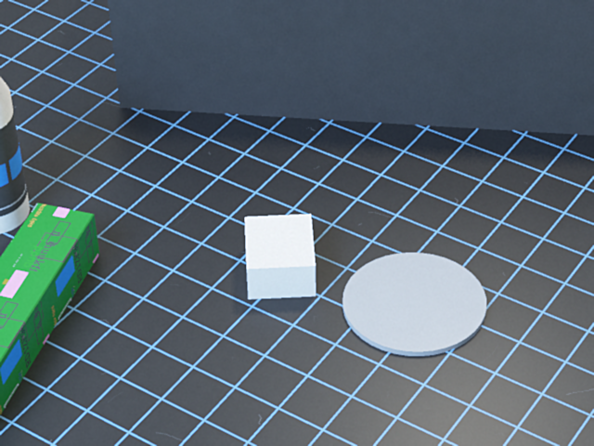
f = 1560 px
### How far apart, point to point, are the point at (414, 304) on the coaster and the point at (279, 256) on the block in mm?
roughly 96 mm

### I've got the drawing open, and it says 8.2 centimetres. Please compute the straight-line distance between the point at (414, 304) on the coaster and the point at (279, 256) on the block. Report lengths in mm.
82 mm

